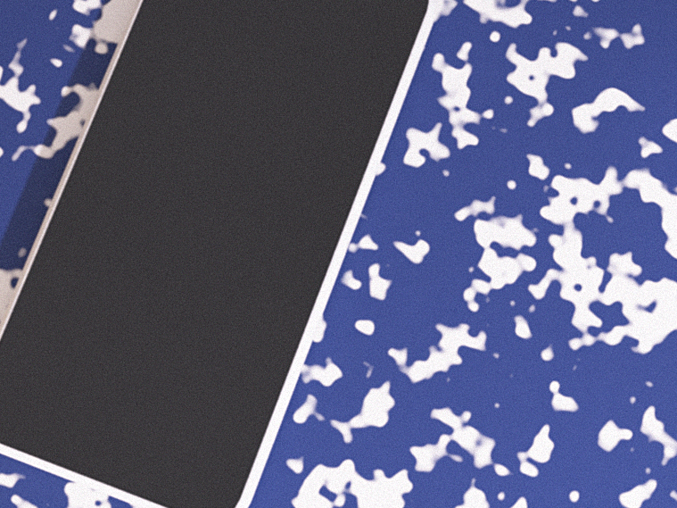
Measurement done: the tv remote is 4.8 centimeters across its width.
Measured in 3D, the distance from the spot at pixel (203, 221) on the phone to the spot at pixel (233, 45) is 4.8 centimeters.
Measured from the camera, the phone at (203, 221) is 36.3 centimeters away.
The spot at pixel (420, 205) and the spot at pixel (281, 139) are 4 centimeters apart.
